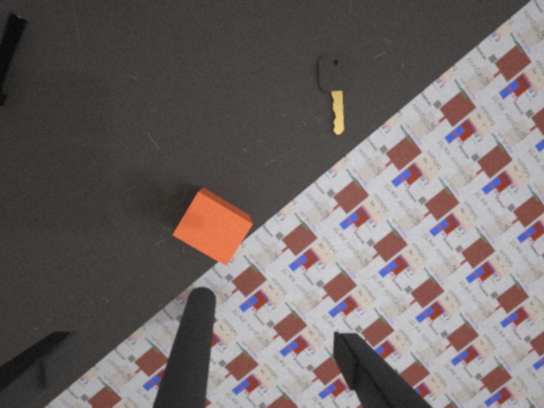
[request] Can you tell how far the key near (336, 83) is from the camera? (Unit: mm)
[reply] About 241 mm.
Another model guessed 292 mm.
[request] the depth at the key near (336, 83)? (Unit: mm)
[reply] Somewhere near 241 mm.
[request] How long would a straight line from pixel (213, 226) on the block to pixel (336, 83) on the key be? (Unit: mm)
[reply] I get 145 mm.
